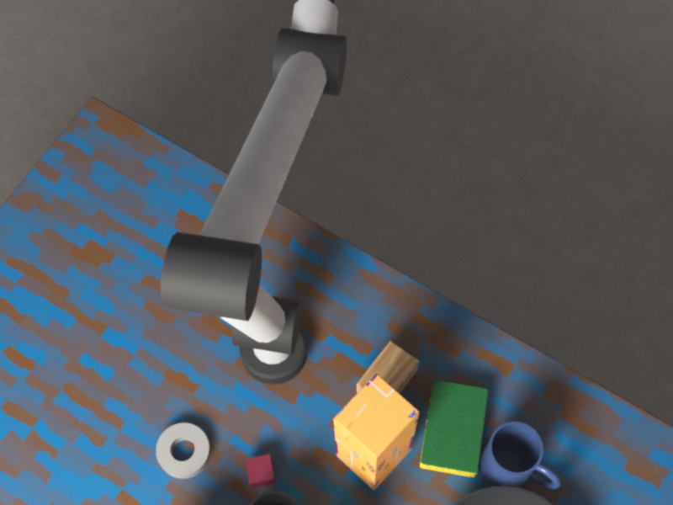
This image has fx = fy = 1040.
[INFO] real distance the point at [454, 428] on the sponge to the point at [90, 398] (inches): 19.3
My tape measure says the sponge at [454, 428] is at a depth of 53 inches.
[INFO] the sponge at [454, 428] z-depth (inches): 53
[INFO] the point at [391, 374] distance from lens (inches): 53.7
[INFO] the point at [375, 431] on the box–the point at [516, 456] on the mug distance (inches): 10.7
